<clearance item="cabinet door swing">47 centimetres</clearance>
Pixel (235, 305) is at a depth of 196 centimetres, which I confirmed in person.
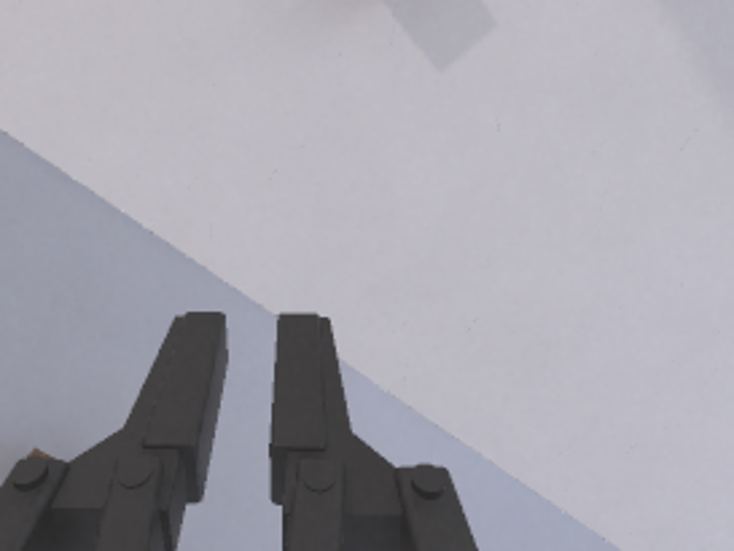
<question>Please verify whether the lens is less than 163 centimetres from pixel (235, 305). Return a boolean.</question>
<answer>False</answer>
